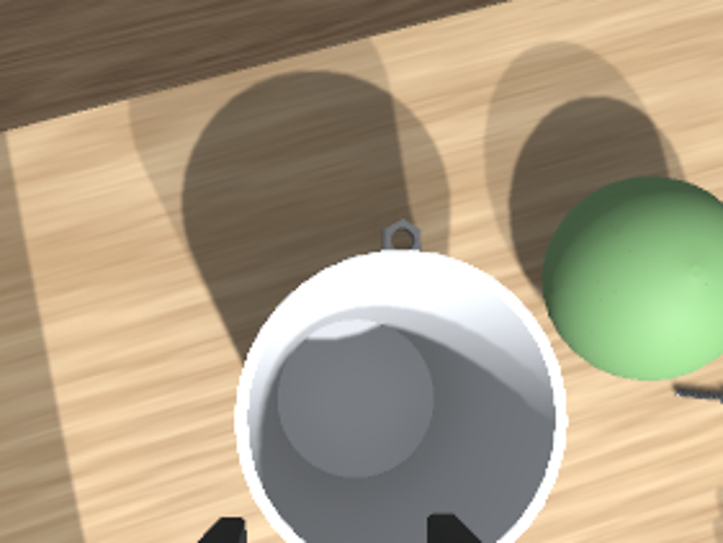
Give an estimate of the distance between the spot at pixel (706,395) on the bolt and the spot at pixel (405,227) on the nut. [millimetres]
Roughly 126 millimetres.
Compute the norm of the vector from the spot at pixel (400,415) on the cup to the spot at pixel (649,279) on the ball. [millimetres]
Roughly 98 millimetres.
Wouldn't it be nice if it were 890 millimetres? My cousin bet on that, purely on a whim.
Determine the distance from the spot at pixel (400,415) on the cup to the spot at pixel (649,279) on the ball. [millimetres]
Roughly 98 millimetres.
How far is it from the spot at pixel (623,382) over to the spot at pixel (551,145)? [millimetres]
Roughly 89 millimetres.
